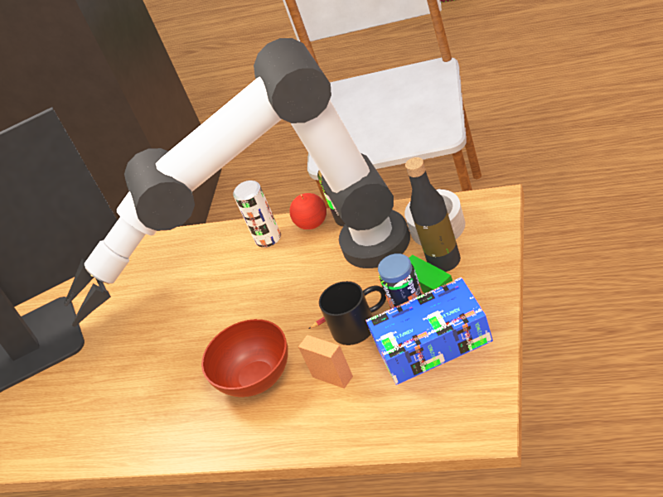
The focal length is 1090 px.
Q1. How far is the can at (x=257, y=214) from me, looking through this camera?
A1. 2.03 m

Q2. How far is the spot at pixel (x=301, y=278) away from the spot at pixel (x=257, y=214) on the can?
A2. 0.15 m

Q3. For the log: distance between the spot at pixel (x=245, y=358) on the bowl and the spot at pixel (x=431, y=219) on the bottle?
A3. 0.4 m

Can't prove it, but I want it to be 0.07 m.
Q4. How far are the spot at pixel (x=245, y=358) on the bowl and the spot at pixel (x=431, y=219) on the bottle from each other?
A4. 0.4 m

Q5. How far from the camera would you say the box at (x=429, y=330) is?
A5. 1.74 m

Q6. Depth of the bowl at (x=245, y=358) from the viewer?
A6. 1.89 m

